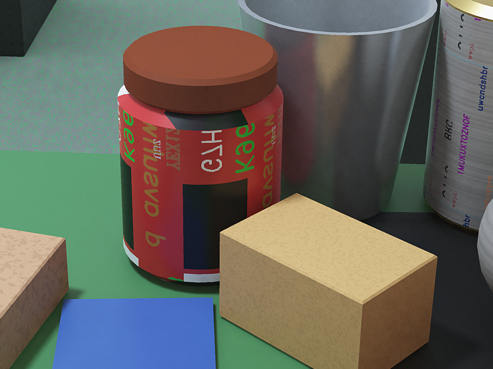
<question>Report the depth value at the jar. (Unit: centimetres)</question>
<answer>46</answer>
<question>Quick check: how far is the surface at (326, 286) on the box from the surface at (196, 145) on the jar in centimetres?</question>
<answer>8</answer>
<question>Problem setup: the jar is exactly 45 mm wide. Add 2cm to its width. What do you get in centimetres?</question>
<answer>6.5</answer>
